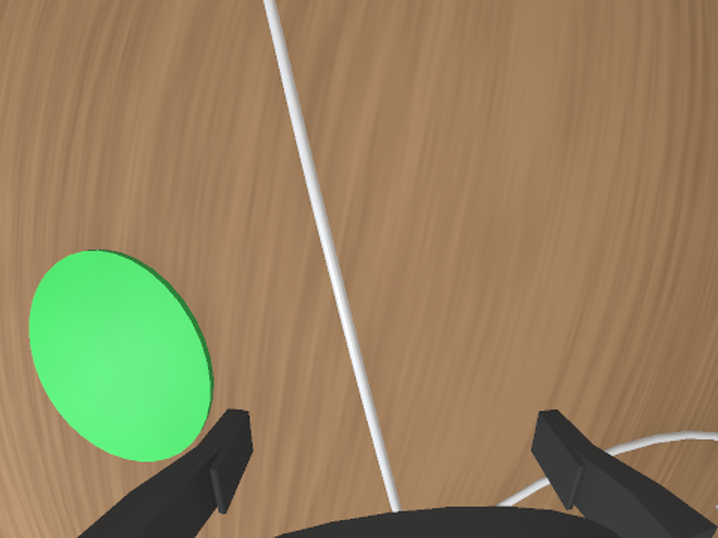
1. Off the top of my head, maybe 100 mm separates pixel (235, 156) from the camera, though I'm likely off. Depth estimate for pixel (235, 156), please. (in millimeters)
135 mm.
